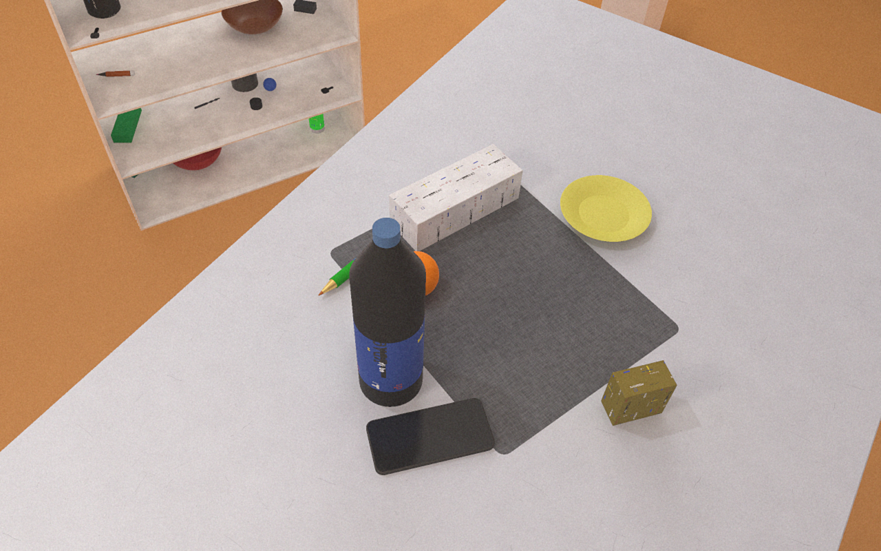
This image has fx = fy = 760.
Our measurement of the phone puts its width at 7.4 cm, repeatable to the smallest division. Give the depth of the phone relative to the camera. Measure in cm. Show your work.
Real size = 7.4 cm (given)
Endpoints: (424, 408), (436, 462)
Size in pixels = √((436 - 424)² + (462 - 408)²) = 55 px
Depth = focal length · real size / size in pixels = 760 · 7.4 / 55 = 102.3 cm
